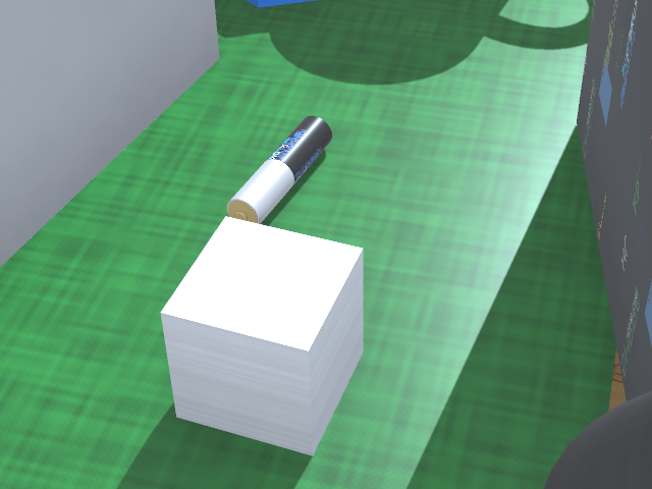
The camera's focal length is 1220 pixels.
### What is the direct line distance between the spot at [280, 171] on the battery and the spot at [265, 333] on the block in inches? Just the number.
3.6

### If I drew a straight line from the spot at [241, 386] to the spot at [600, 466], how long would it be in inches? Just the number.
5.3

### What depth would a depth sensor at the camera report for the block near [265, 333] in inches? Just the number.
10.2

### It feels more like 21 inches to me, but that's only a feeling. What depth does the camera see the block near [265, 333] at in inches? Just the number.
10.2

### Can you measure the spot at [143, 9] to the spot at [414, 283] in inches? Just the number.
4.5

